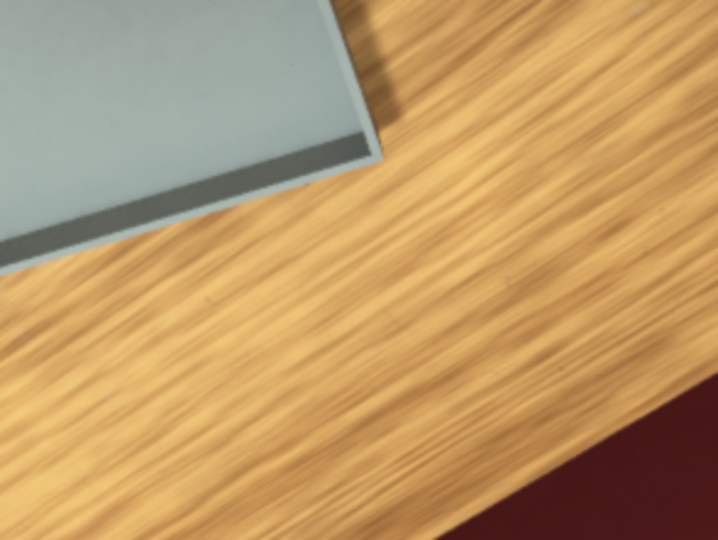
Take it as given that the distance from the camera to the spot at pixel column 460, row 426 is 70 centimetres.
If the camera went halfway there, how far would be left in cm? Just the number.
35
